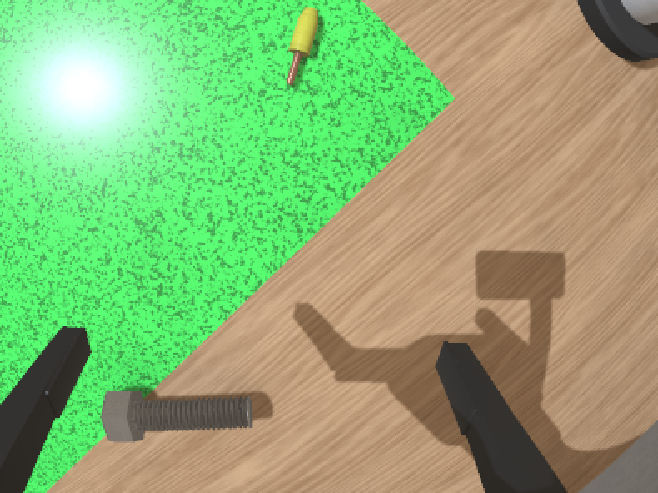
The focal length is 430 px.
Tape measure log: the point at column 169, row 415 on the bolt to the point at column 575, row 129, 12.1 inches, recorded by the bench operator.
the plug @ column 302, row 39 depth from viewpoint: 8.1 inches
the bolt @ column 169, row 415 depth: 8.9 inches
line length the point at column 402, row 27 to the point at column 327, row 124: 2.8 inches
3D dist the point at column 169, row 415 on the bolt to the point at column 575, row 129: 12.1 inches
